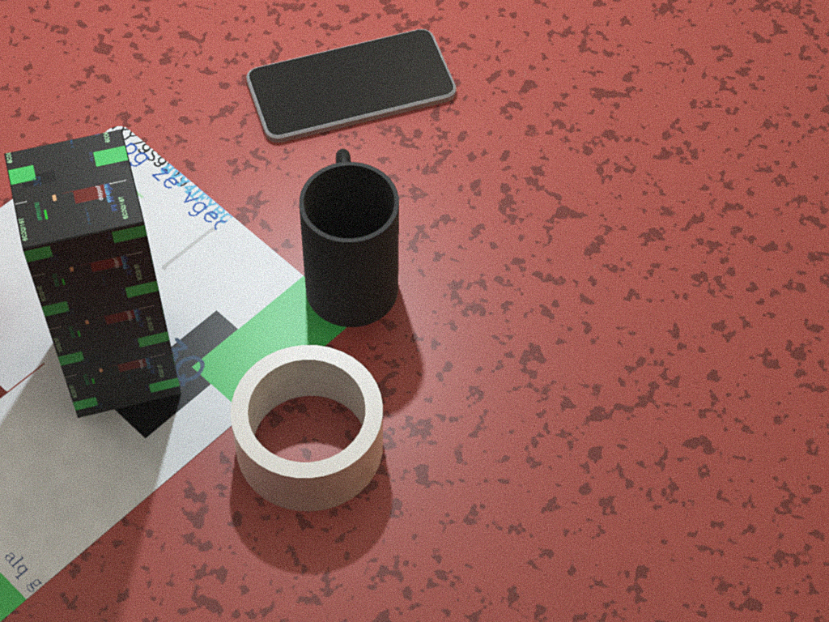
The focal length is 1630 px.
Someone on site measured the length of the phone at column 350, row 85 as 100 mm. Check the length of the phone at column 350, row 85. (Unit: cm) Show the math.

Real size = 10.0 cm (given)
Answer: 10.0 cm
